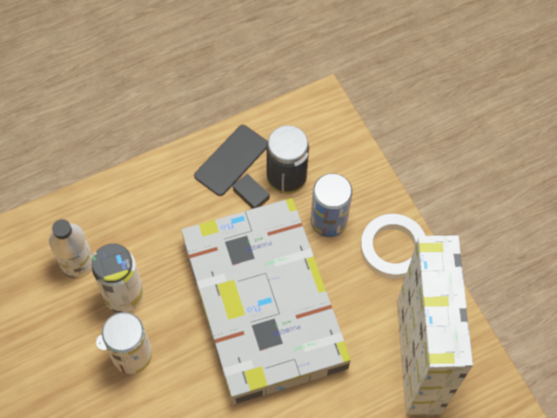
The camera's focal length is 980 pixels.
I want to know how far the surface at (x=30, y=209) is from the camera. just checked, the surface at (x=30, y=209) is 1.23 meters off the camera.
1.23 meters
